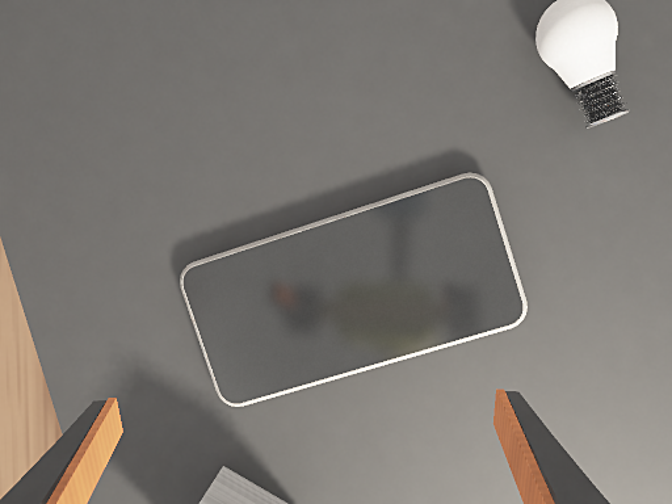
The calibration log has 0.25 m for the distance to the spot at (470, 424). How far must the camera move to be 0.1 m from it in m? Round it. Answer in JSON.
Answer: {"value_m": 0.15}
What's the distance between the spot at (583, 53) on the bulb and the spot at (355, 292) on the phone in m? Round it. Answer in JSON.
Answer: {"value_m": 0.12}
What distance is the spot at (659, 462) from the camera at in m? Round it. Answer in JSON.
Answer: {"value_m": 0.24}
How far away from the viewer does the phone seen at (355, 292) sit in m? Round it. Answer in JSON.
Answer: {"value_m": 0.24}
